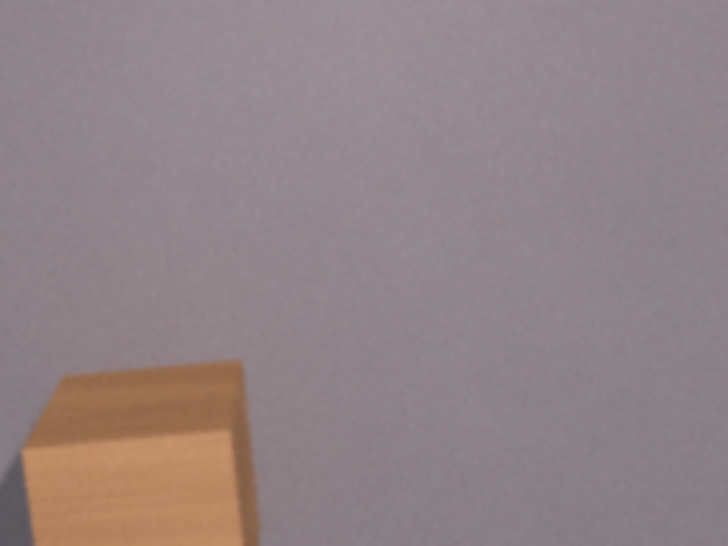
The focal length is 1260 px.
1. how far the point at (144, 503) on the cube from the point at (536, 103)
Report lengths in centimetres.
around 6.1 centimeters
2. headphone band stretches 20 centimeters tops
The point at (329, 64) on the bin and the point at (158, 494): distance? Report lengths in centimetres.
around 5 centimeters
